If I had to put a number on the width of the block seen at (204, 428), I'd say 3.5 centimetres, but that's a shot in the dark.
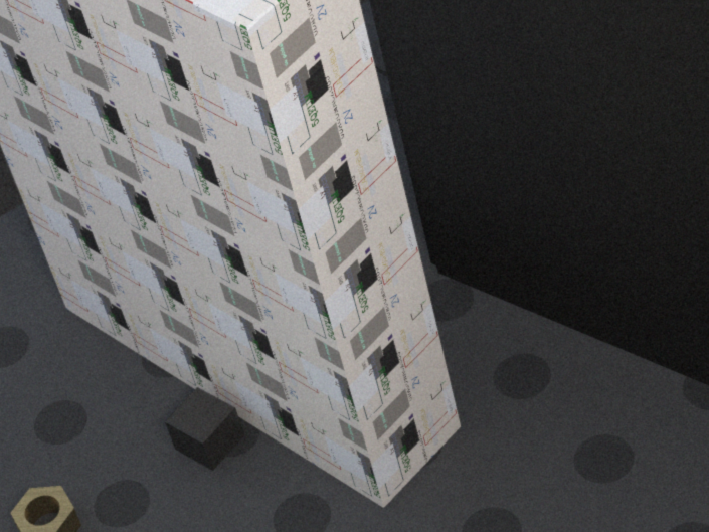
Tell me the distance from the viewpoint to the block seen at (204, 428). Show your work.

Real size ≈ 3.0 cm
Edge pixels: (180, 406), (229, 450)
Size in the image = sqrt((229 - 180)^2 + (450 - 406)^2) = 66 px
Focal length ≈ 2410 px
Depth = focal length * real size / size in the image = 2410 * 3.0 / 66 = 109.5 cm
